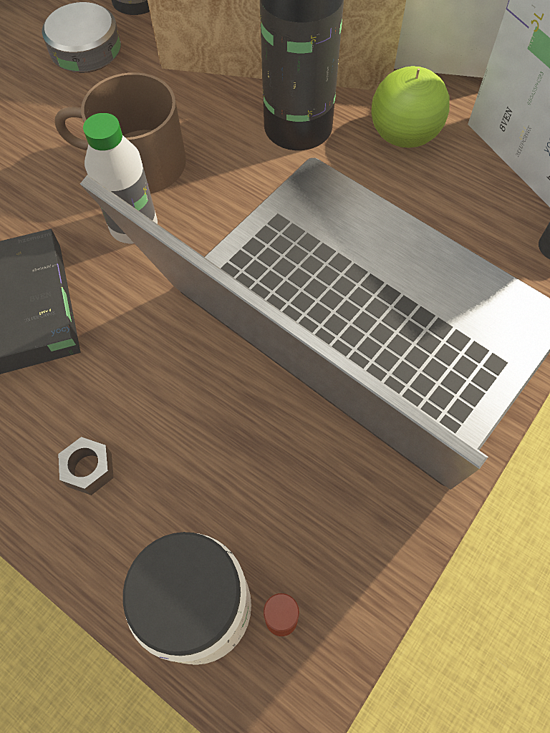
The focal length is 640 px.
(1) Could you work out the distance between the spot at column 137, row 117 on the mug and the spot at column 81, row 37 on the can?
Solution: 0.133 meters
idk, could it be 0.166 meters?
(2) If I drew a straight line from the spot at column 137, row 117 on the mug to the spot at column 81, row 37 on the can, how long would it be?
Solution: 0.133 meters
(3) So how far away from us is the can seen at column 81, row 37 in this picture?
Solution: 0.725 meters
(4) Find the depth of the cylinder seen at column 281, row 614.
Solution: 0.433 meters
